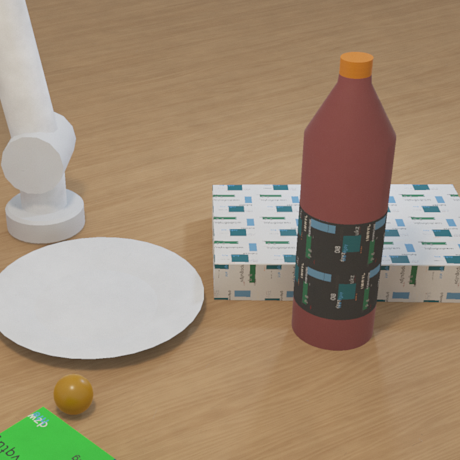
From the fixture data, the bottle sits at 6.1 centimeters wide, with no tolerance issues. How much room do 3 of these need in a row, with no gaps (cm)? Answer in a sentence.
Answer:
That comes to 18.3 centimeters.
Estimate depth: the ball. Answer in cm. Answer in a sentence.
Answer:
The depth of the ball is 63 centimeters.
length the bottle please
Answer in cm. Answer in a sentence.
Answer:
The true length of the bottle, not its pixel size, is 22.7 centimeters.
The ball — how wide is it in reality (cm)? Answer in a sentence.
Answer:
The width of the ball is 2.8 centimeters.
